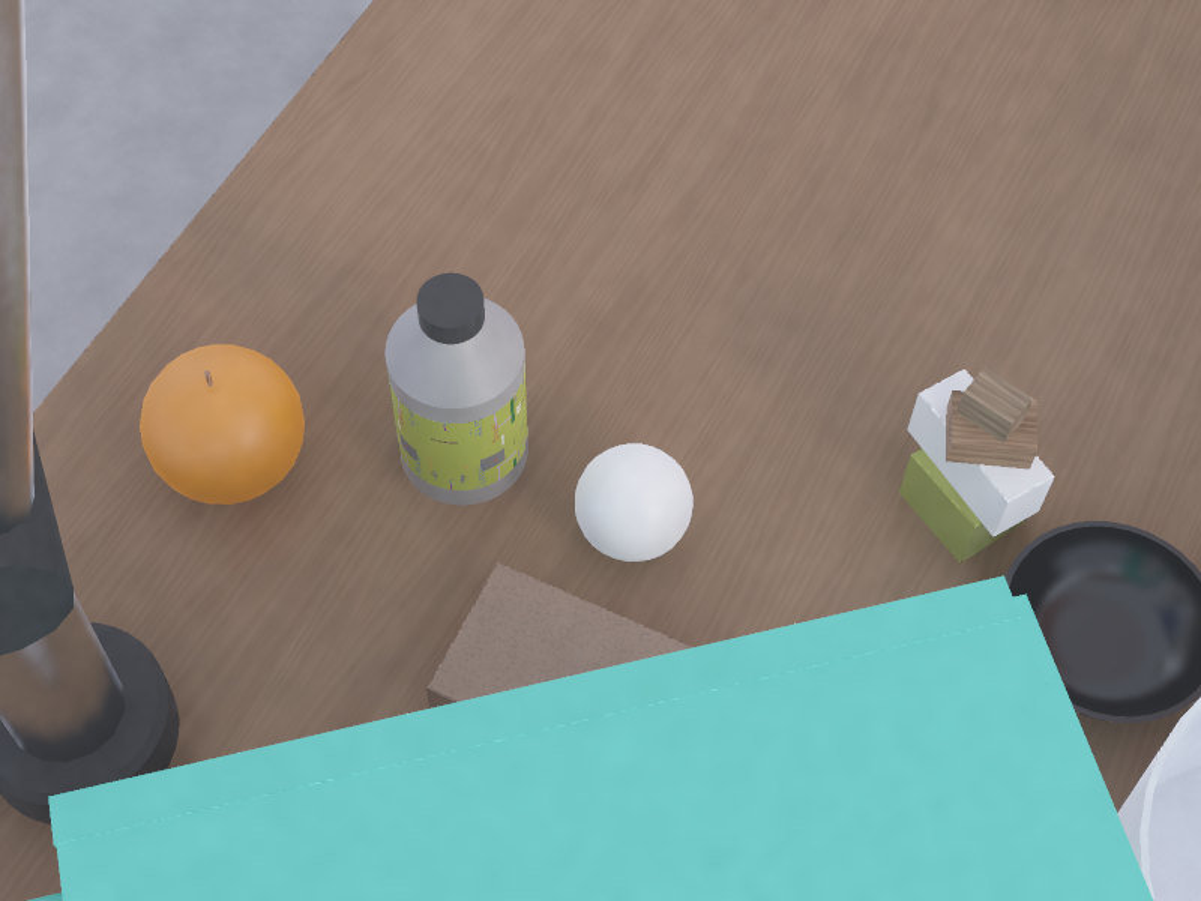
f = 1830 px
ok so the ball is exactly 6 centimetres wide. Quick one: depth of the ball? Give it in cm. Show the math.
Actual size: about 6.0 cm (from the question)
Edges: (575, 502), (691, 502)
Size in the image = 691 - 575 = 116 px
Distance from the camera = focal length * actual size / size in the image = 1830 * 6.0 / 116 = 94.7 cm
